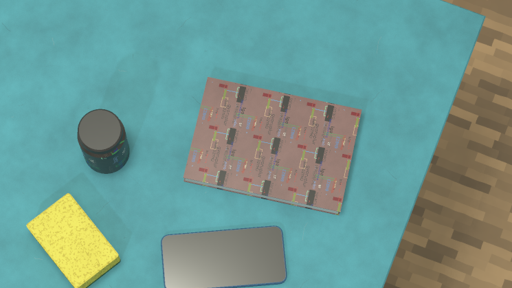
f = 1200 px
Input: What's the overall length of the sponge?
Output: Roughly 11 cm
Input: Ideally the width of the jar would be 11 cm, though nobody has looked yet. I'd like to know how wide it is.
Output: Roughly 6 cm
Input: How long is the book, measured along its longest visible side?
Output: Roughly 21 cm
